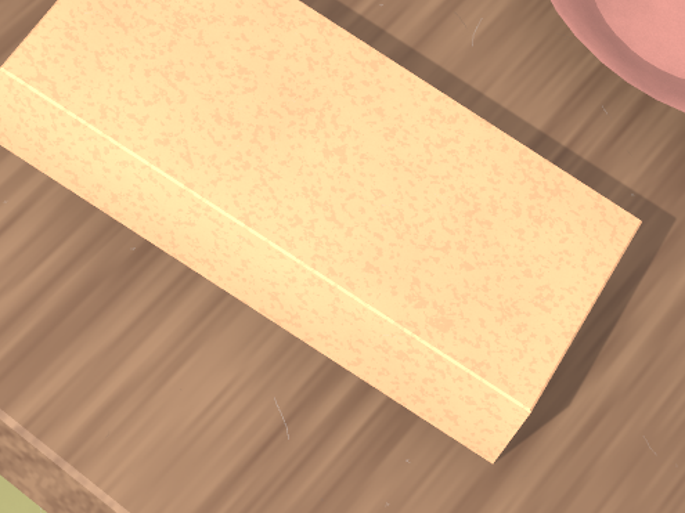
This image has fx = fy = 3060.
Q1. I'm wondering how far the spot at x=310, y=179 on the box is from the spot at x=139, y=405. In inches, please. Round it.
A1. 4 inches

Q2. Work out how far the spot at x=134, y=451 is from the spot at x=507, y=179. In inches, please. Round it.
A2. 7 inches

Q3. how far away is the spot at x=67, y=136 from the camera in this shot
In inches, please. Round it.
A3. 42 inches

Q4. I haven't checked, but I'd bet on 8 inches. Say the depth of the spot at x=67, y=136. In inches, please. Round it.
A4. 42 inches

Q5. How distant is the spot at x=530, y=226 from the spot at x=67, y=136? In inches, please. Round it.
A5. 7 inches

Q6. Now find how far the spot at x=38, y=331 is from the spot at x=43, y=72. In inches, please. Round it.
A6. 4 inches

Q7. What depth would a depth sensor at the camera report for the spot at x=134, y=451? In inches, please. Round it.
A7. 40 inches

